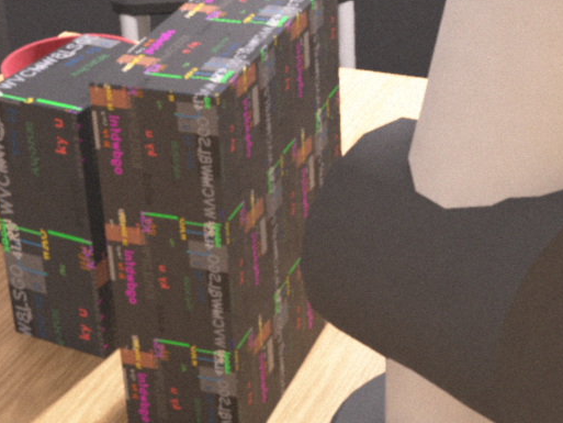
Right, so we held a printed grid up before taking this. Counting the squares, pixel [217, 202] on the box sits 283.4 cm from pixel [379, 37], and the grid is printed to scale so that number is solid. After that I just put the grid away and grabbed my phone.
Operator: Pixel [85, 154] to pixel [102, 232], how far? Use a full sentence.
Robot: Taking depth into account, pixel [85, 154] and pixel [102, 232] are 5 cm apart.
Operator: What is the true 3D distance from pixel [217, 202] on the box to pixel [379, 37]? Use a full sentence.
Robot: From pixel [217, 202] on the box to pixel [379, 37] it is 283.4 cm.
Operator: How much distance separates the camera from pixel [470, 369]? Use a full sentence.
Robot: Relative to the camera, pixel [470, 369] sits at a depth of 54.8 cm.
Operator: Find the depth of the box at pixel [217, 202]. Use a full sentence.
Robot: The depth of the box at pixel [217, 202] is 62.5 cm.
